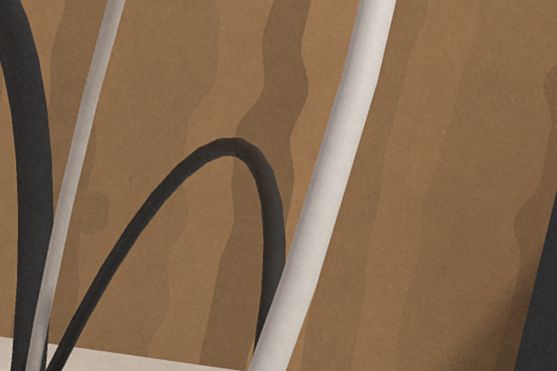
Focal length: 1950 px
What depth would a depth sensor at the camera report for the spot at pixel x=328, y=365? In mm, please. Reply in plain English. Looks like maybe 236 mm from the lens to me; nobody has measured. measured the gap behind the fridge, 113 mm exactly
I'd say 768 mm.

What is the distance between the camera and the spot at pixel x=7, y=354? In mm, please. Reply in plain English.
Roughly 743 mm from the viewpoint.

